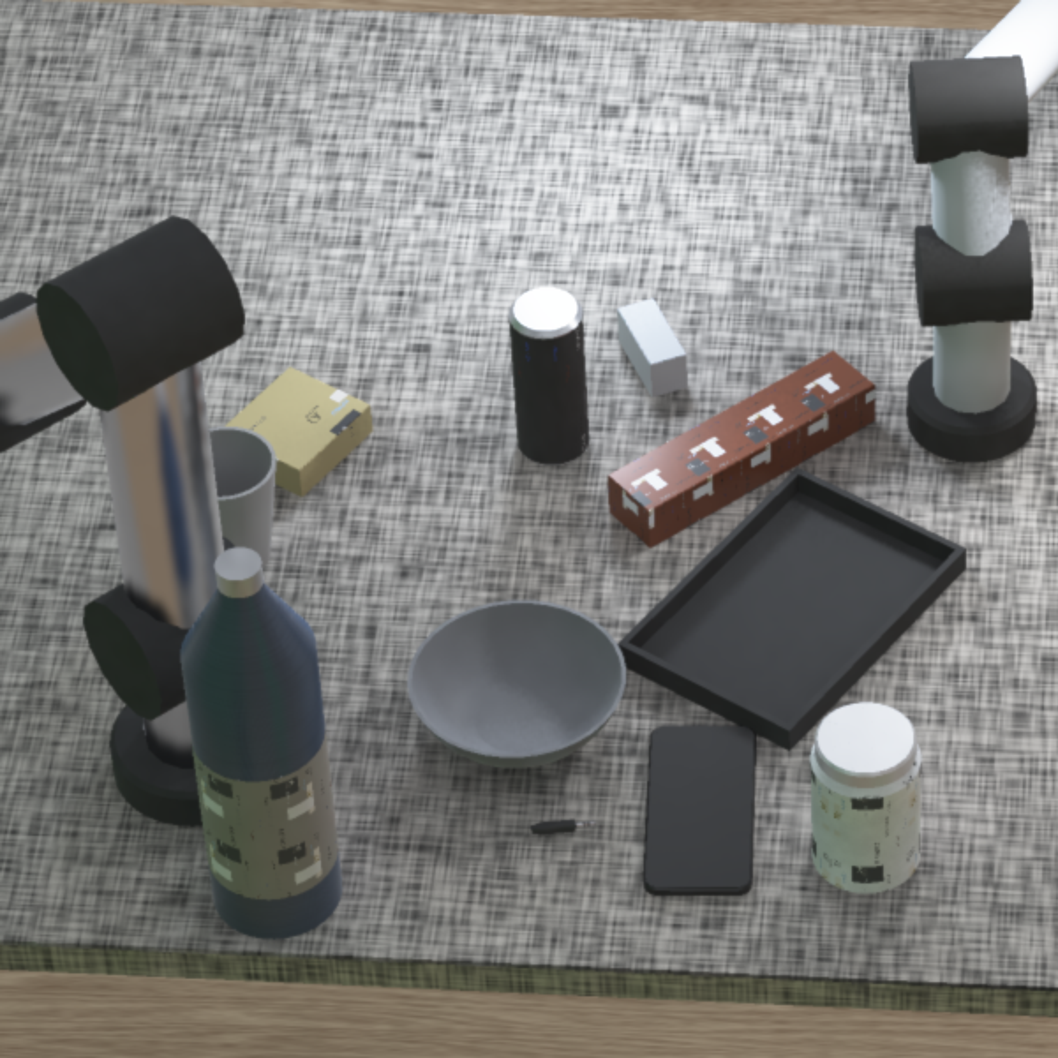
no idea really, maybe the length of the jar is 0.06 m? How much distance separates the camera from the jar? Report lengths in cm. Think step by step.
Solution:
Physical size ≈ 13.1 cm
Edges: (865, 704), (865, 893)
Size in the image = 893 − 704 = 189 px
Focal length ≈ 5330 px
Depth = focal length × physical size ÷ size in the image = 5330 × 13.1 ÷ 189 = 369.4 cm
